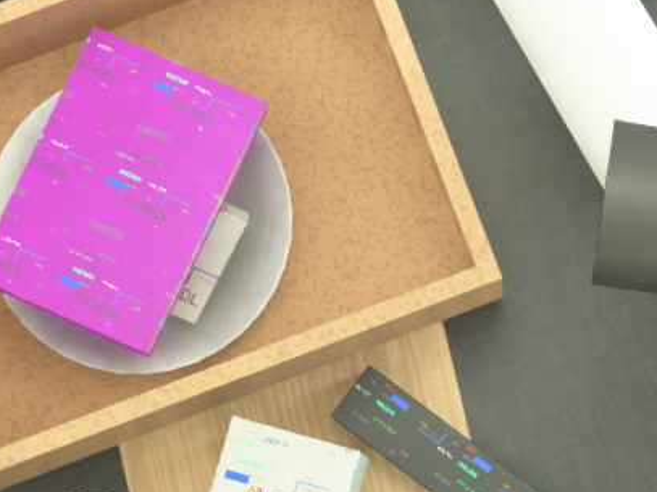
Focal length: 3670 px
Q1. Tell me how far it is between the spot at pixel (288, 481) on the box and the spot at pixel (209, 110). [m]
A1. 0.27 m.

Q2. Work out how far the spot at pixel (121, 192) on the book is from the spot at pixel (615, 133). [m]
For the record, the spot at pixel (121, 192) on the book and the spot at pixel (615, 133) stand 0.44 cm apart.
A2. That 0.44 cm doesn't fit this picture. I'd estimate 0.44 m.

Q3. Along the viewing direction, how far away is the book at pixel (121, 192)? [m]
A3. 2.57 m.

